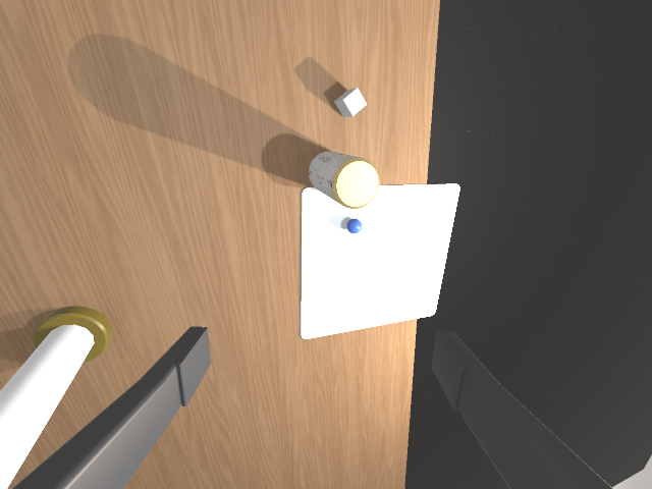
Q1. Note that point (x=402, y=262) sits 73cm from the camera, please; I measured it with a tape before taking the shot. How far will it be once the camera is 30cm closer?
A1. 43cm

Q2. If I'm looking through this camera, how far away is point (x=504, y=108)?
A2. 158.4cm

